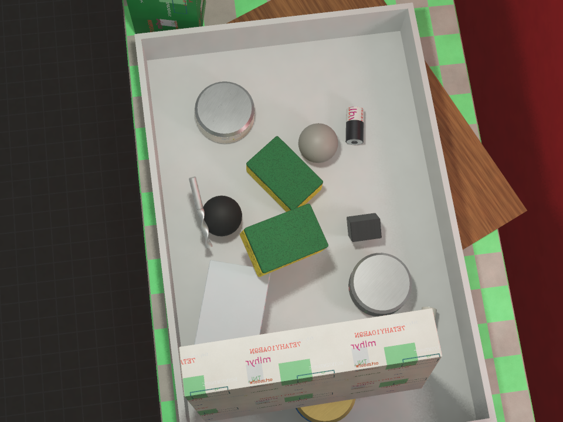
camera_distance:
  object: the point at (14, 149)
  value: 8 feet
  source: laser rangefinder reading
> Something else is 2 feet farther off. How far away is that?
10 feet
